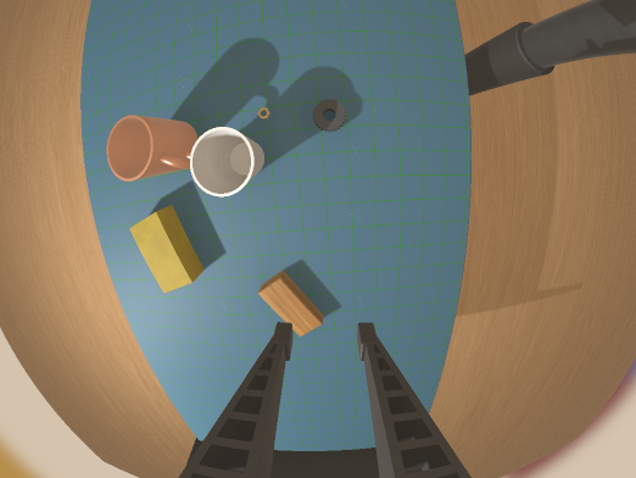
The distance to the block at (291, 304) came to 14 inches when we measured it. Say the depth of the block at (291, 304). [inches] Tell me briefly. The block at (291, 304) has a depth from the camera of 14 inches.
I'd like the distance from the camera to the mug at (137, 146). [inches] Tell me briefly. The mug at (137, 146) has a depth from the camera of 10.5 inches.
